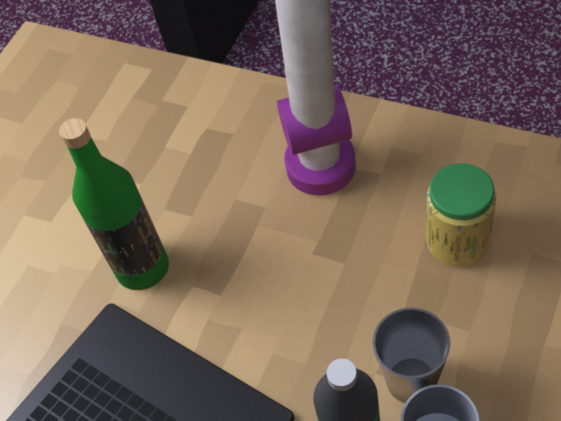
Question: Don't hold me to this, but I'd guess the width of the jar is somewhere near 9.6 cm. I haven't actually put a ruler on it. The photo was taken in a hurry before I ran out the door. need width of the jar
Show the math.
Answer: Depth ≈ 111.4 cm
Edges: (427, 213), (494, 215)
Span in the image = √((494 - 427)² + (215 - 213)²) = 67 px
Focal length ≈ 870 px
Actual span = depth × span in the image / focal length = 111.4 × 67 / 870 = 8.6 cm
